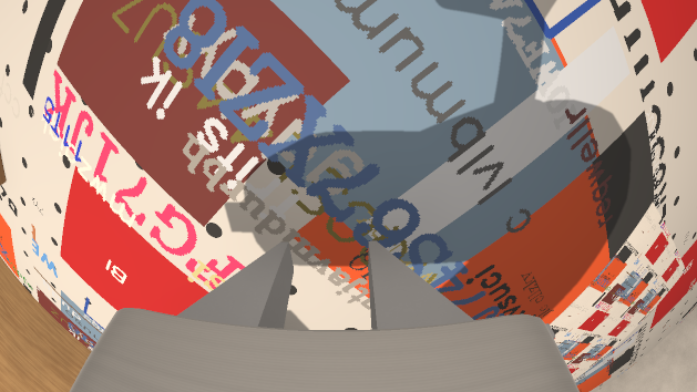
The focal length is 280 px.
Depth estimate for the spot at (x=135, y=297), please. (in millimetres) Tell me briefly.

It's roughly 154 millimetres from the lens.

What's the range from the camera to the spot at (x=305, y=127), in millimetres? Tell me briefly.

99 millimetres or so.

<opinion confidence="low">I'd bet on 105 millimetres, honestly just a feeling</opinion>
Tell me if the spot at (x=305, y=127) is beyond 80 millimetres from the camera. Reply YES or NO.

YES

